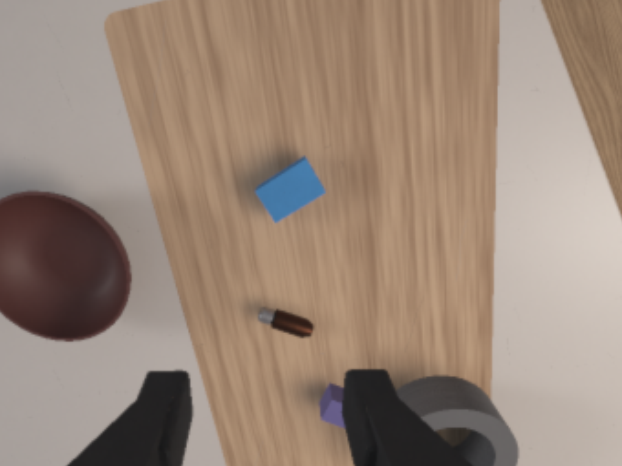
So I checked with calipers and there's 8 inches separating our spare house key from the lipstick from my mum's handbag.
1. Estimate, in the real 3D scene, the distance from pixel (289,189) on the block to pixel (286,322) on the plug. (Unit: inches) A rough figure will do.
It comes to 5 inches.
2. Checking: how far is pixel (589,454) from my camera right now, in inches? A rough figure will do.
Depth: 18 inches.
